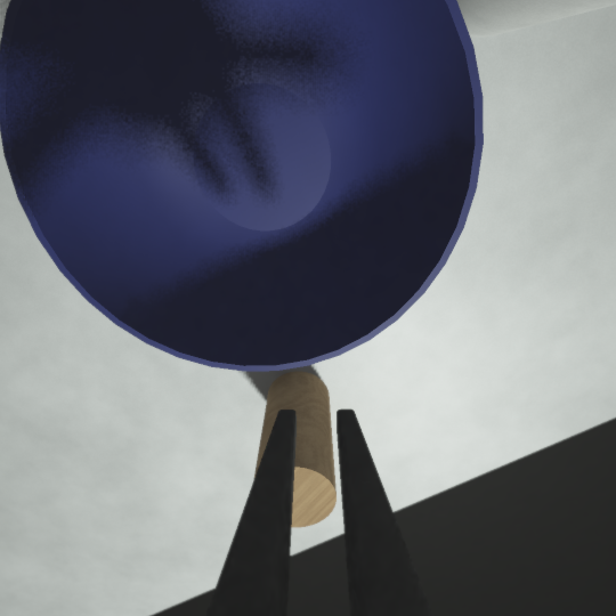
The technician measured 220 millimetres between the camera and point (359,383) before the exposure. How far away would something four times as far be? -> 880 millimetres
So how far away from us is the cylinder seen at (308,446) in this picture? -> 165 millimetres
